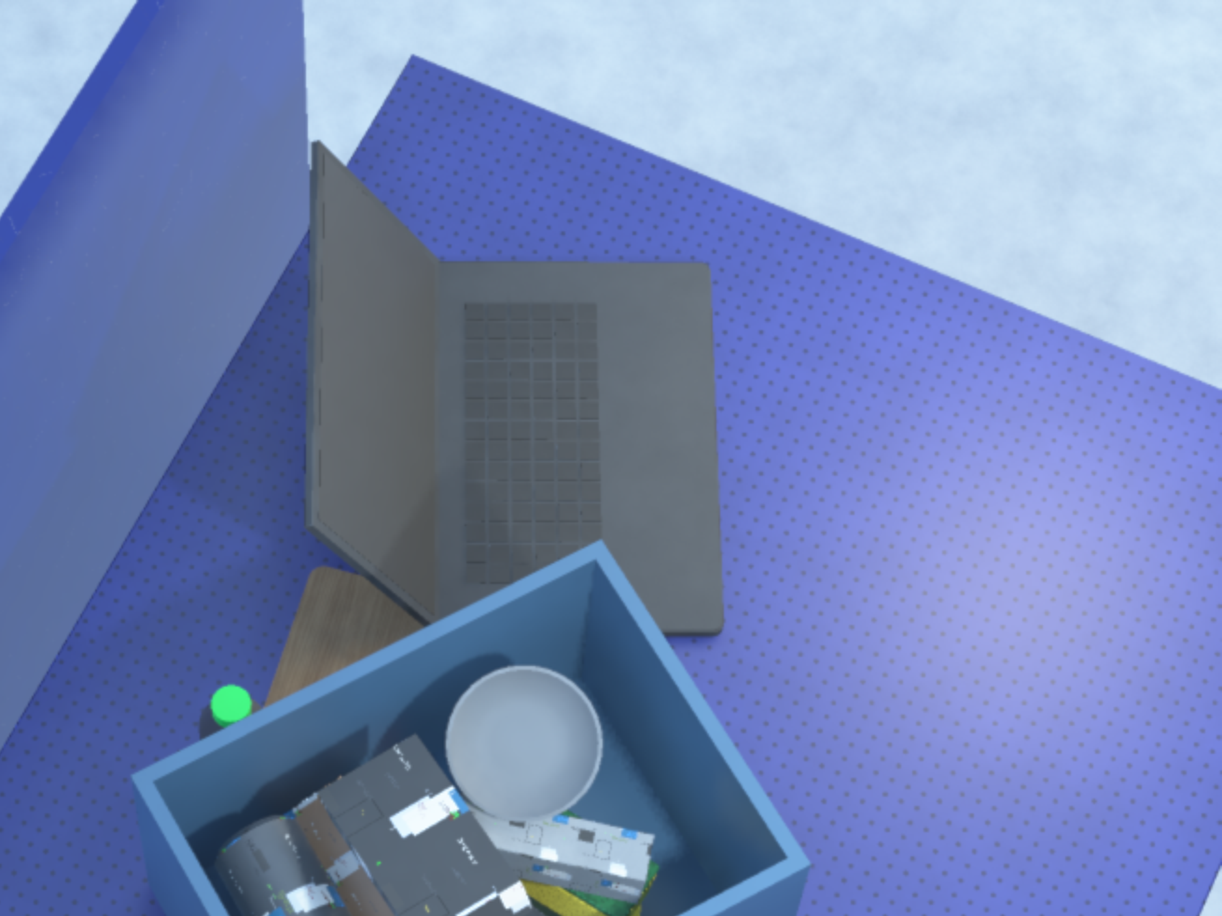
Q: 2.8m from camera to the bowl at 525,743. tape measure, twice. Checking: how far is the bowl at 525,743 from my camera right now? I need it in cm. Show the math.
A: Depth = 280.0 cm (from the question)
There's nothing to calculate: the depth is 280.0 cm.
